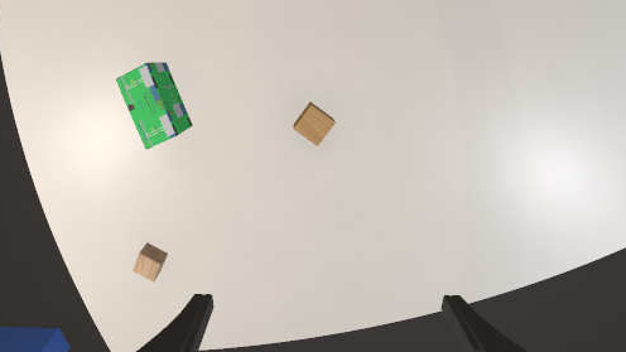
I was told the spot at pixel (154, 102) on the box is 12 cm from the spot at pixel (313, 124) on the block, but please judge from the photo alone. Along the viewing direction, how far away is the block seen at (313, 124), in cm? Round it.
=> 36 cm
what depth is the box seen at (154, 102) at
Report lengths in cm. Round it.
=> 32 cm
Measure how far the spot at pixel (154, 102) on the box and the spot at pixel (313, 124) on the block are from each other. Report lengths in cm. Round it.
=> 15 cm
